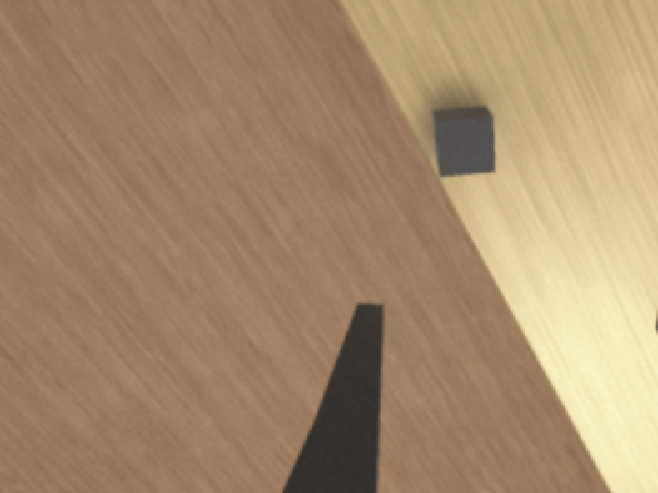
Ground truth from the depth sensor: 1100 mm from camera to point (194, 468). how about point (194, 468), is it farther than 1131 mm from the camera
no
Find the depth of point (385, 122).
around 825 mm
